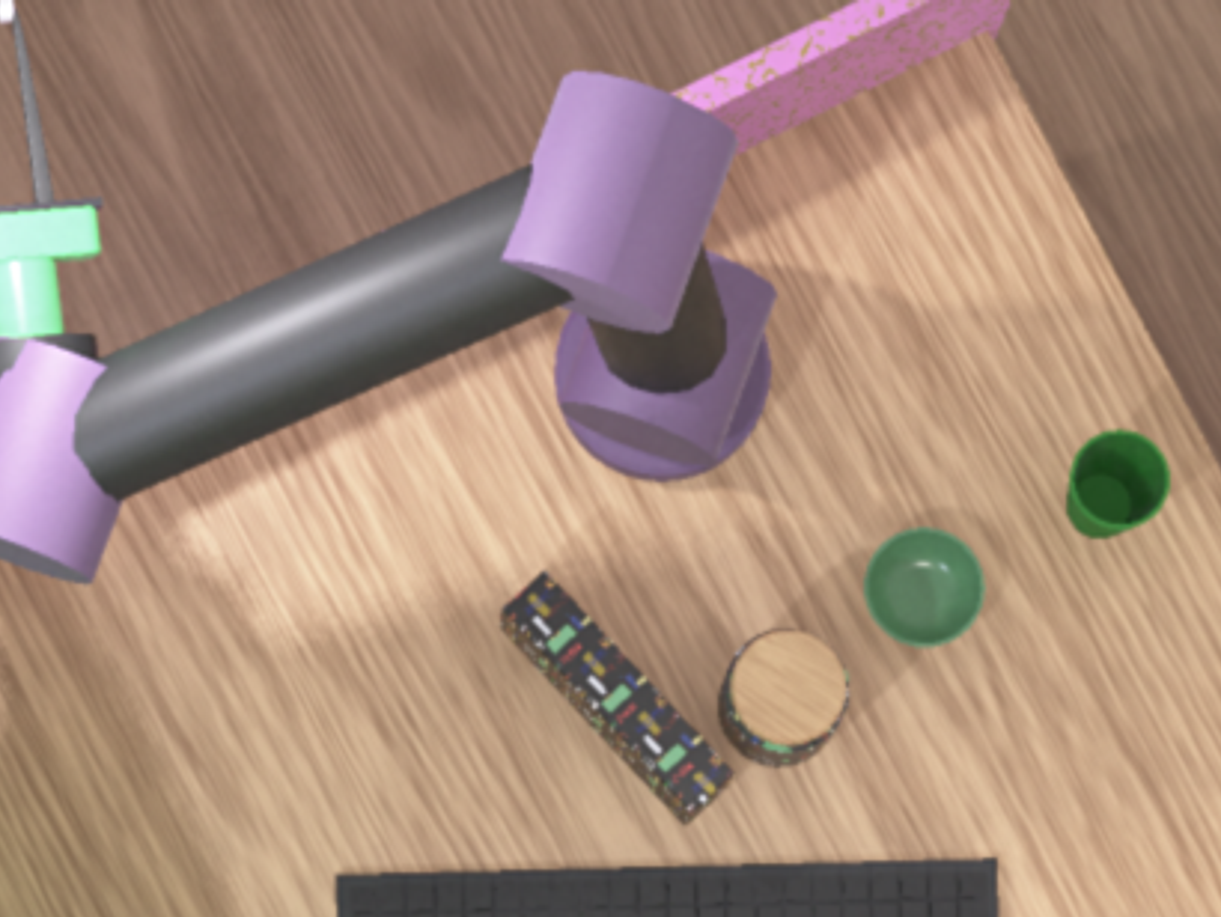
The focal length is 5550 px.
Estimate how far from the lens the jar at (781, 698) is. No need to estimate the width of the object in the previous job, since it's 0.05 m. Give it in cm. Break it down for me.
Physical span ≈ 7.8 cm
Edges: (728, 670), (837, 725)
Apparent span = √((837 − 728)² + (725 − 670)²) = 122 px
Depth = focal length × physical span ÷ apparent span = 5550 × 7.8 ÷ 122 = 354.8 cm
